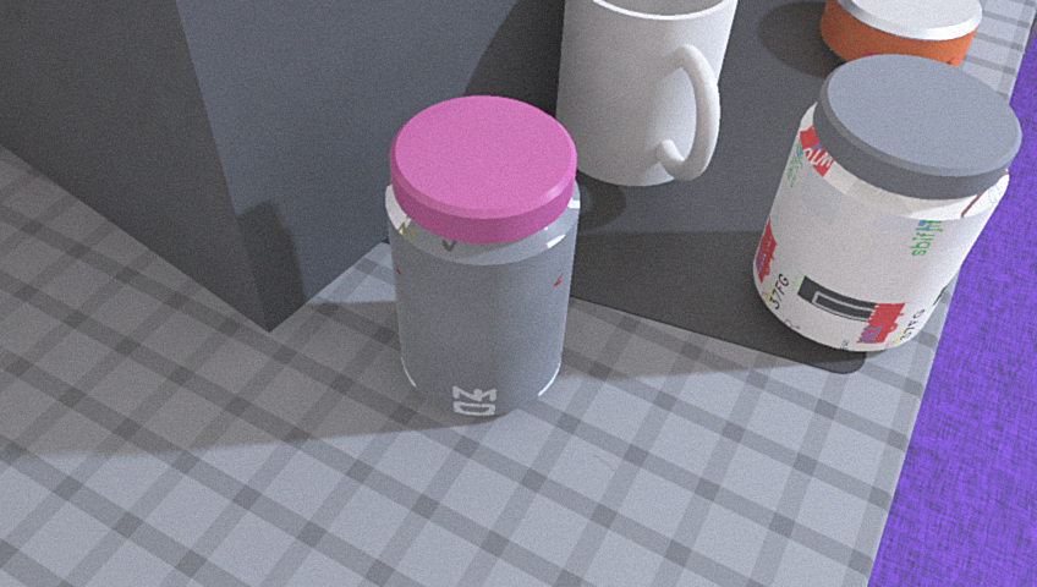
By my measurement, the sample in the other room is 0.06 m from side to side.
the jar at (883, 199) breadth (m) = 0.076
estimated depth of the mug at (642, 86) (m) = 0.403
